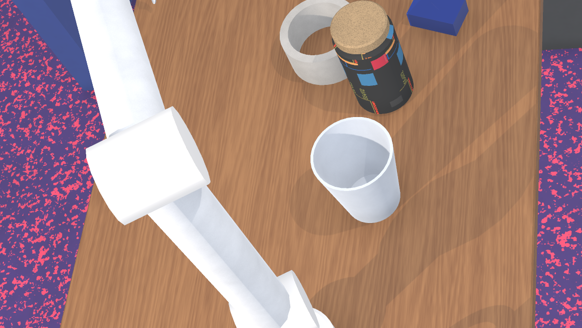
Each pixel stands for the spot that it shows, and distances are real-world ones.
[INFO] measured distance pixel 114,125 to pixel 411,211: 0.497 m
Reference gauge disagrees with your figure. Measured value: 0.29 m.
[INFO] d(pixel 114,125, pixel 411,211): 0.29 m
